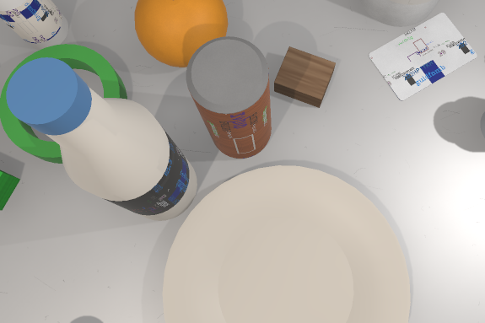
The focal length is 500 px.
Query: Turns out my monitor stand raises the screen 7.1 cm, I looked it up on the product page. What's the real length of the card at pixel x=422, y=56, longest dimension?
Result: 8.5 cm.
